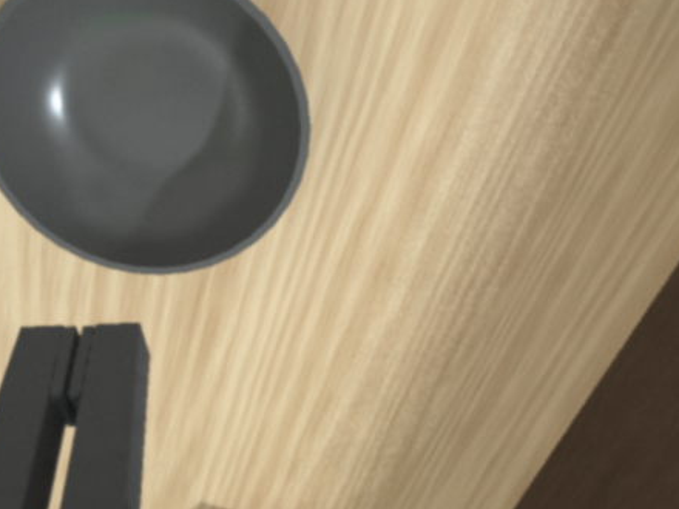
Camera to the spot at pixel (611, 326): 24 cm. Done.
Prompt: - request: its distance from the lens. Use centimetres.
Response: 24

